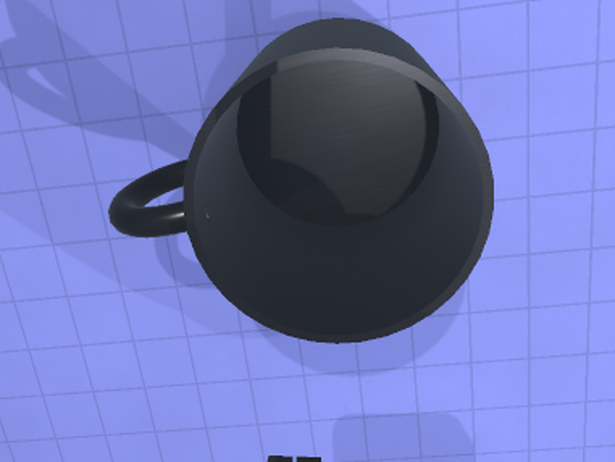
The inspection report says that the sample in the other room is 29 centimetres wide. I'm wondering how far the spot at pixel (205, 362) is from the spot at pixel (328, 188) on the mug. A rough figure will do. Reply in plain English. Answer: They're about 11 centimetres apart.
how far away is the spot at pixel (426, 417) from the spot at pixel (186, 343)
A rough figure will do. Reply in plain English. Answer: Straight line: 12 centimetres.
